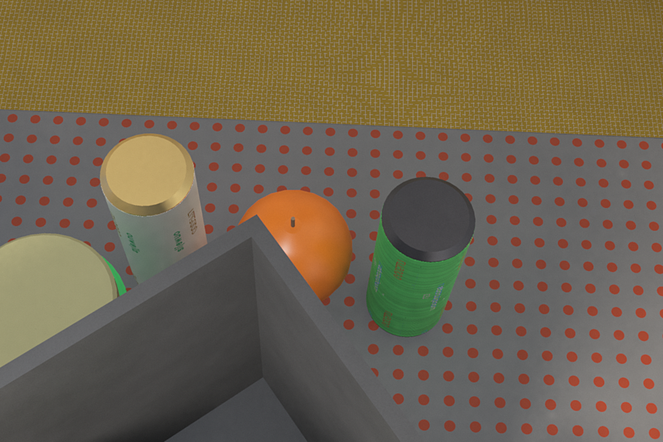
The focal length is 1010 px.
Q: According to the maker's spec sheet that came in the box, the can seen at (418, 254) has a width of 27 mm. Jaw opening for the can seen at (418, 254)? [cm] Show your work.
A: Actual size ≈ 2.7 cm (from the question)
Answer: 2.7 cm
